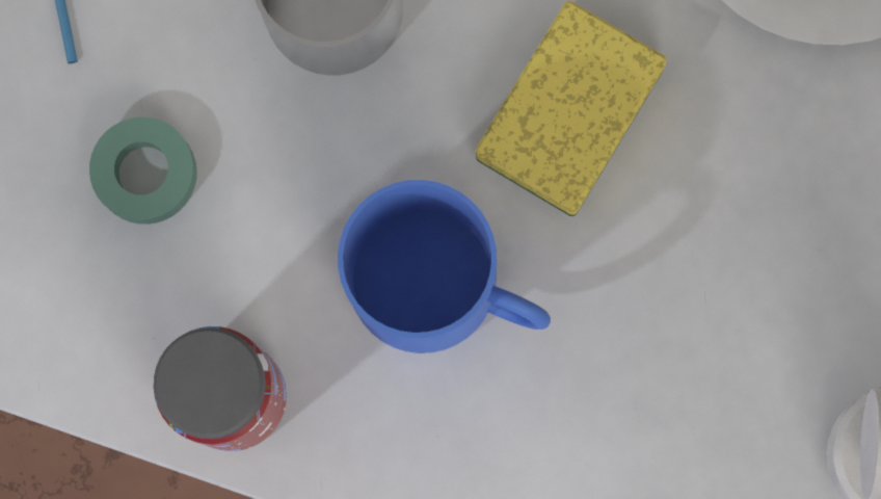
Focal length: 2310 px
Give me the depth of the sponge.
The depth at the sponge is 1.35 m.
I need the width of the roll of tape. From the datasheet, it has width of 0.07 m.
Measured across, the roll of tape comes to 0.07 m.
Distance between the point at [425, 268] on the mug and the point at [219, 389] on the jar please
In the real scene, the point at [425, 268] on the mug and the point at [219, 389] on the jar are separated by 0.19 m, point to point.
